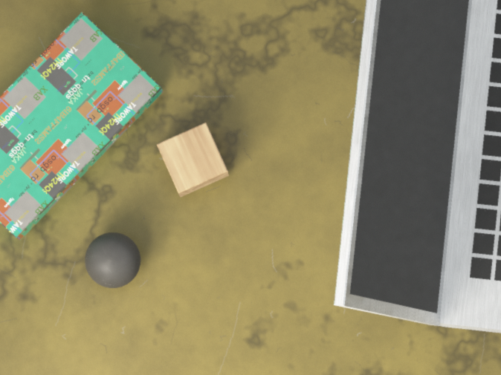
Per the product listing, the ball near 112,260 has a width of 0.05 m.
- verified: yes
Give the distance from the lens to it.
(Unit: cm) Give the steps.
Physical span = 5.0 cm (given)
Edges: (85, 260), (140, 260)
Span in pixels = 140 − 85 = 55 px
Focal length ≈ 2720 px
Depth = focal length × physical span ÷ span in pixels = 2720 × 5.0 ÷ 55 = 247.3 cm
